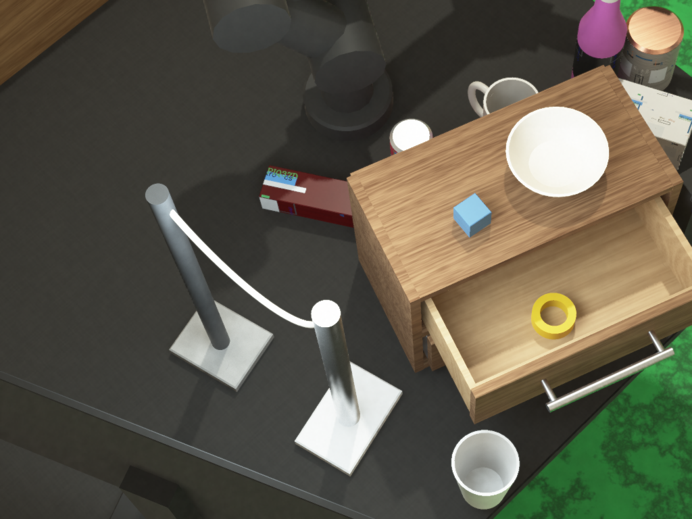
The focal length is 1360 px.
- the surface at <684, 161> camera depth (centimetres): 178
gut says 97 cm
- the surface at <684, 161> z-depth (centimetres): 178
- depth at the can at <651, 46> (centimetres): 173
